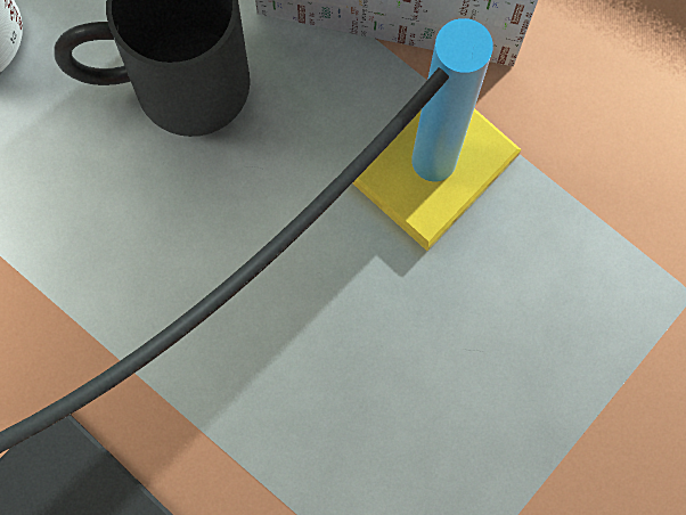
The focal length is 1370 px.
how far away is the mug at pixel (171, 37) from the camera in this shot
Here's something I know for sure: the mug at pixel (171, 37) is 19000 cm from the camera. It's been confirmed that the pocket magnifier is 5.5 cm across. 19000 cm can't be right. It looks like about 83.5 cm.
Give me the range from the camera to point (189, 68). 71.8 cm
